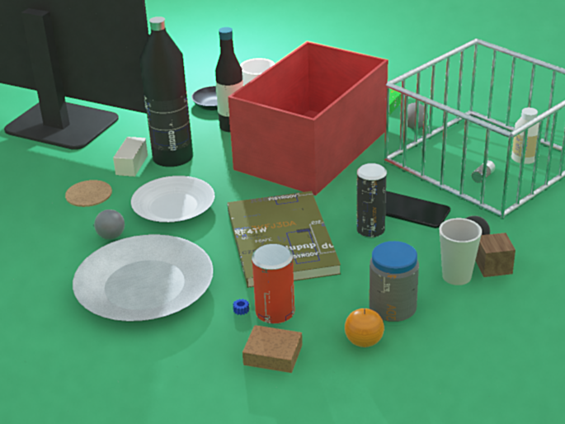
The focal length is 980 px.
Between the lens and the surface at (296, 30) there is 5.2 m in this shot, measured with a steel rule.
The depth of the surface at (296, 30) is 5.2 m.
